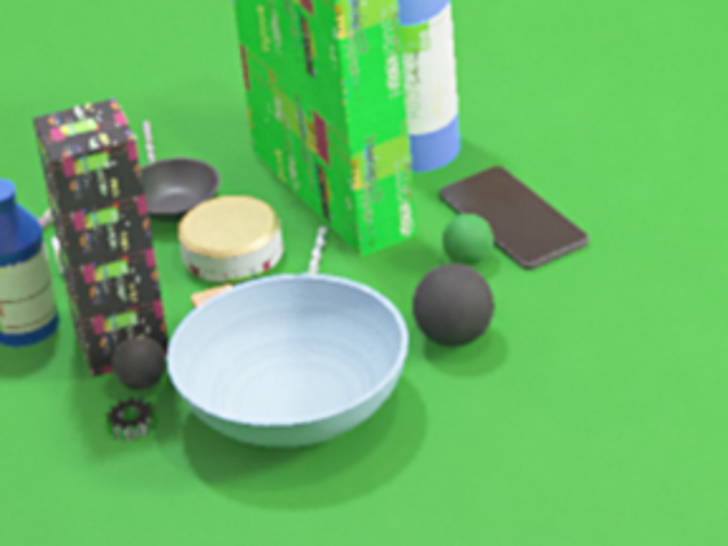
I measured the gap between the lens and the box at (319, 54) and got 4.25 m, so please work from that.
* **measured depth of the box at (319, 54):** 4.25 m.
